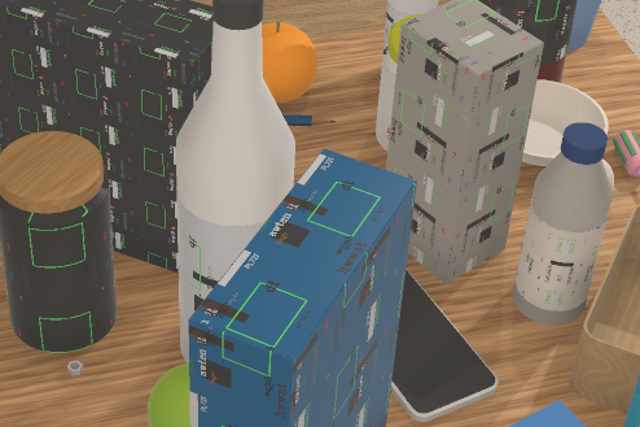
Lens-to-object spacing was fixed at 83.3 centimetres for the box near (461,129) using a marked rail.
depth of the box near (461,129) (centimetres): 83.3
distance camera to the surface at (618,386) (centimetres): 83
